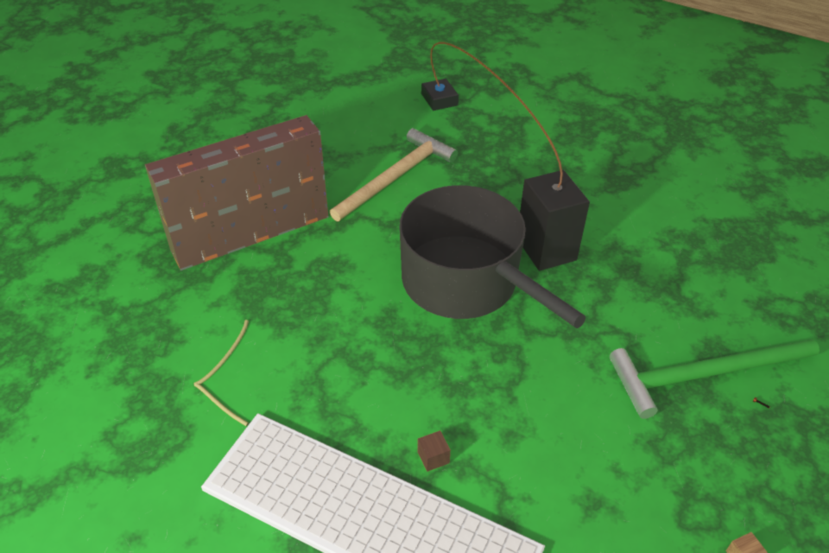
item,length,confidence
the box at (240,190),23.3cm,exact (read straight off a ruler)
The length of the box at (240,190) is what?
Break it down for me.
Physical span ≈ 23.3 cm (from the question)
No estimate is needed, so the answer is 23.3 cm.
